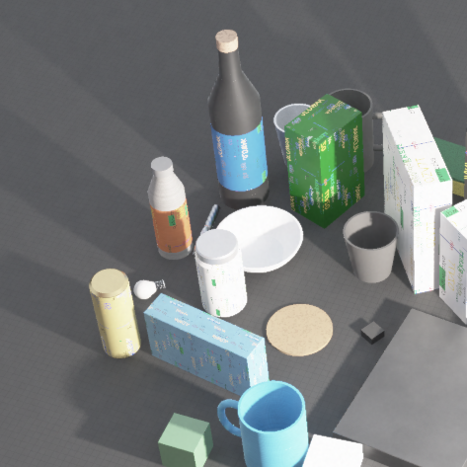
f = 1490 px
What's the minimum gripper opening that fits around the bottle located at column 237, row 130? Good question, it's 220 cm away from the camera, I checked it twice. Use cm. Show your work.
Depth ≈ 220.0 cm (given)
Opposite edges: (211, 122), (261, 116)
Apparent size = √((261 - 211)² + (122 - 116)²) = 50 px
Actual size = depth × apparent size / focal length = 220.0 × 50 / 1490 = 7.4 cm
